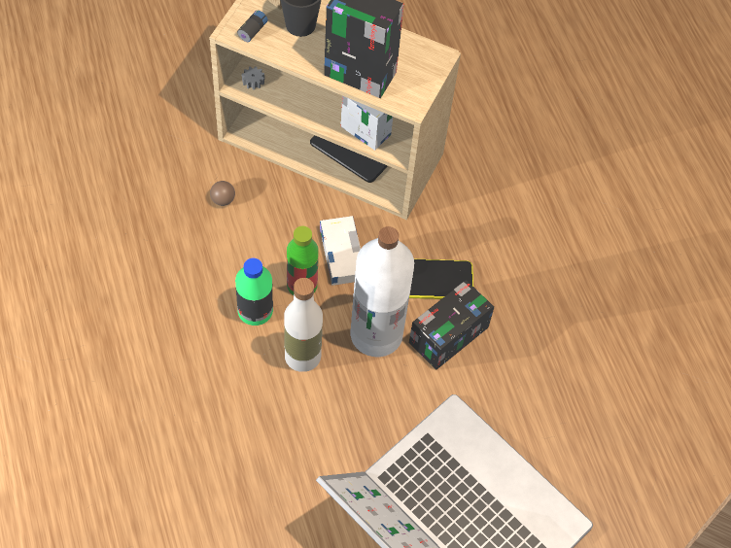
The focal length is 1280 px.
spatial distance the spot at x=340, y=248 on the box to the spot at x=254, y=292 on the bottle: 0.2 meters
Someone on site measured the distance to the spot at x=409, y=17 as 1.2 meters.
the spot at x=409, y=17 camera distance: 1.2 meters
